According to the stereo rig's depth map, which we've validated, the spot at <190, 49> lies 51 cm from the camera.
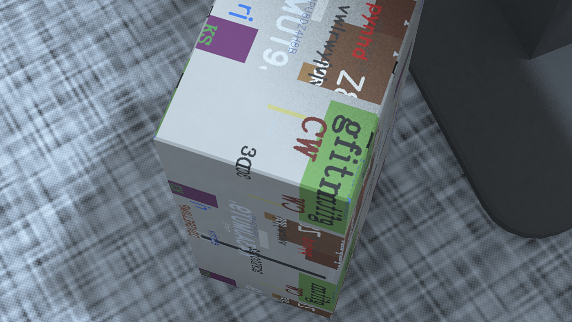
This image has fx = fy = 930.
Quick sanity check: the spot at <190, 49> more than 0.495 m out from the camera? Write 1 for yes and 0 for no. 1
